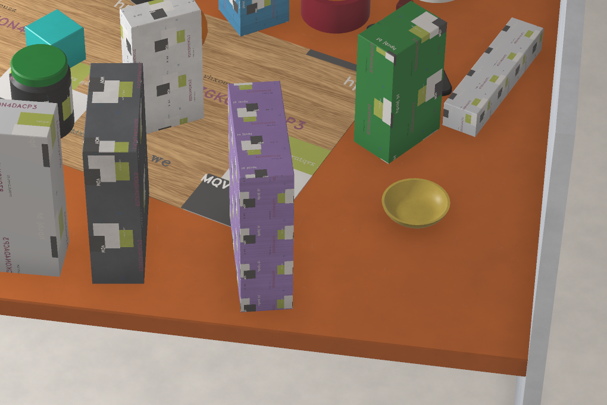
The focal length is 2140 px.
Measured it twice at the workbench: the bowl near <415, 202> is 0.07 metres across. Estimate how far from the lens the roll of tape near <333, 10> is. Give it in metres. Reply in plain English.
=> It's 2.4 metres away.
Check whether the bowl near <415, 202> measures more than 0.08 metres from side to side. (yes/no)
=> no
